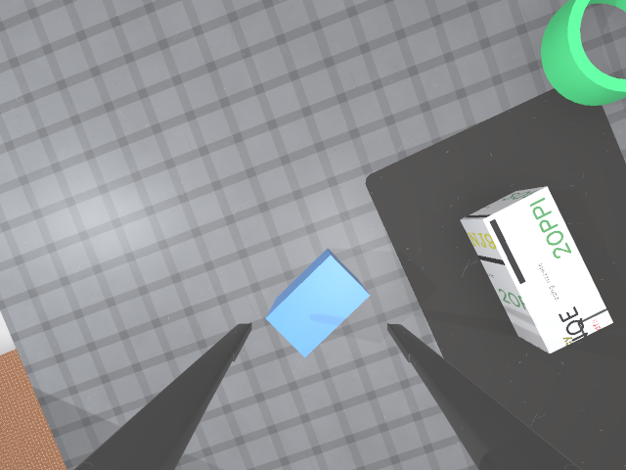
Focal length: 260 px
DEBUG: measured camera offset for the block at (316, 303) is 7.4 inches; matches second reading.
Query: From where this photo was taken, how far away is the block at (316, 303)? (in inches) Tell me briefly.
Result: Depth: 7.4 inches.
